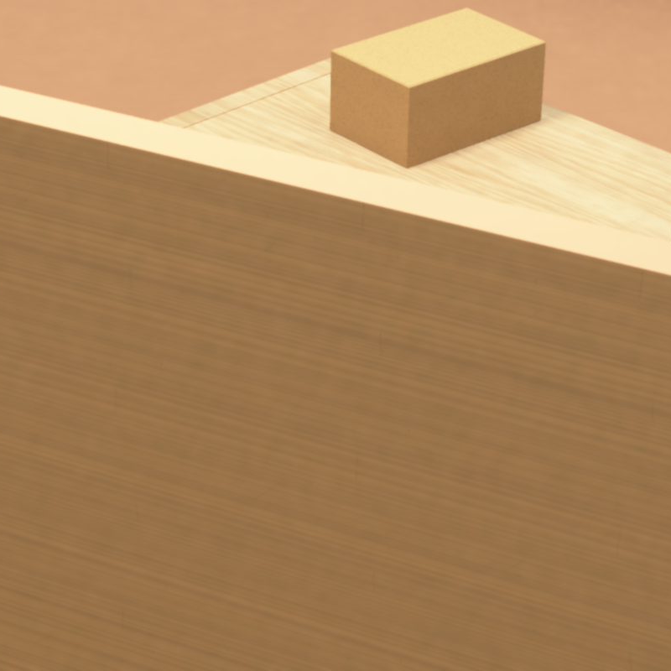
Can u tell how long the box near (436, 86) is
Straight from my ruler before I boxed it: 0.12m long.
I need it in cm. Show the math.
Actual size = 12.0 cm, as given
Answer: 12.0 cm
